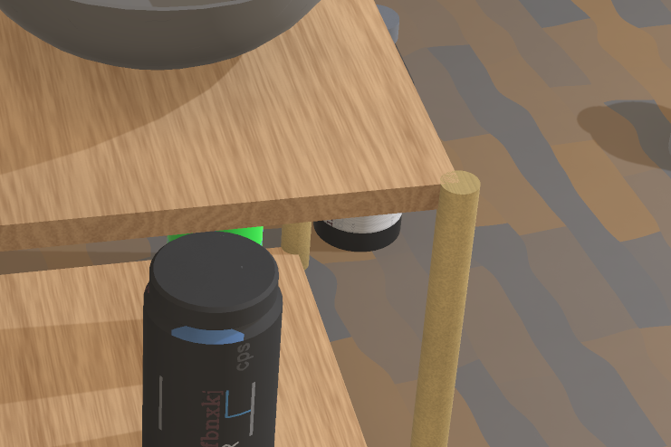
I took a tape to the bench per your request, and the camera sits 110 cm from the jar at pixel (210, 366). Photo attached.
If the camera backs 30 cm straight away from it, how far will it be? 140 cm.
